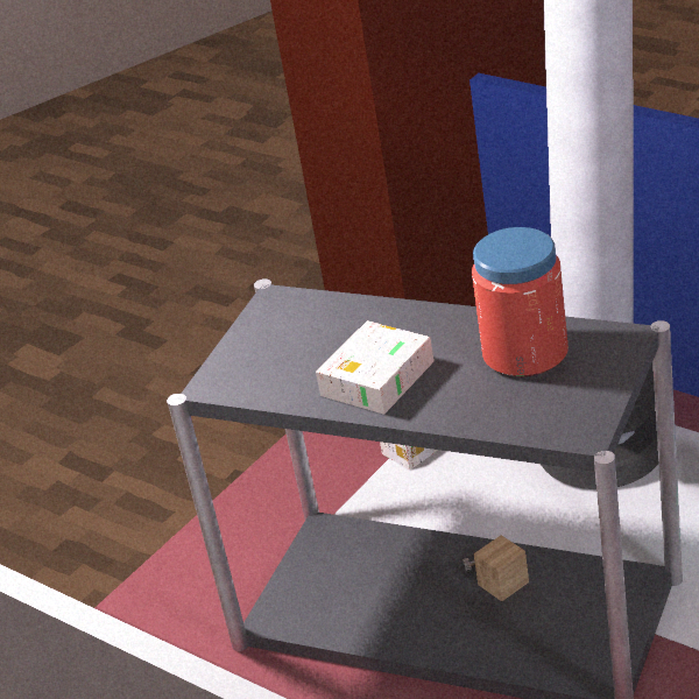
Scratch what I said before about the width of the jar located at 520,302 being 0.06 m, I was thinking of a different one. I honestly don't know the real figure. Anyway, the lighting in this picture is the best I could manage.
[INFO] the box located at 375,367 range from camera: 1.5 m
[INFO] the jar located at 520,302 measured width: 0.07 m
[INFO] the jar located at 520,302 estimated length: 0.13 m
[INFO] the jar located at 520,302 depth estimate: 1.46 m
